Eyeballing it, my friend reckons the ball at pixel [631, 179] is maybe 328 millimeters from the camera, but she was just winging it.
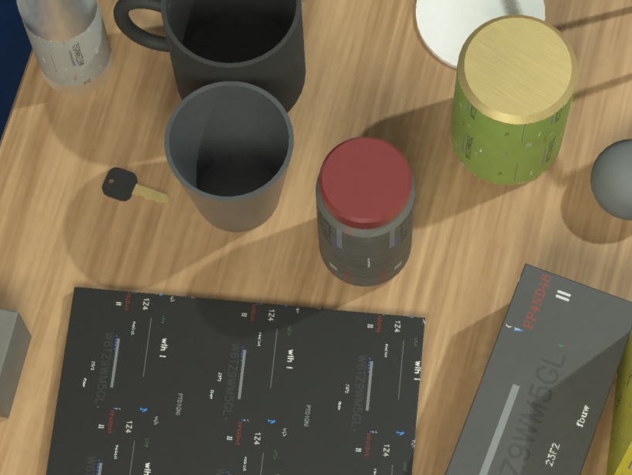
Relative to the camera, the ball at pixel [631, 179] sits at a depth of 1245 millimeters.
